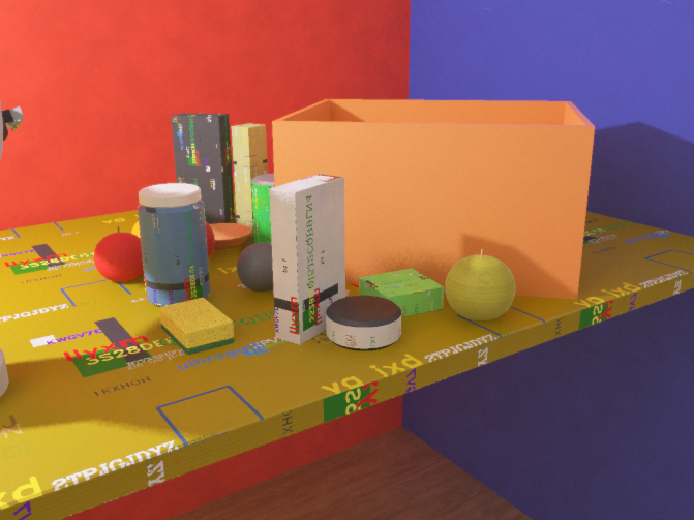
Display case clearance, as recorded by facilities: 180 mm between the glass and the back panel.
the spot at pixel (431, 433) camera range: 1857 mm
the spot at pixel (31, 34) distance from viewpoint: 1176 mm
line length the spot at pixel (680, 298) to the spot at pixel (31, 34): 1202 mm
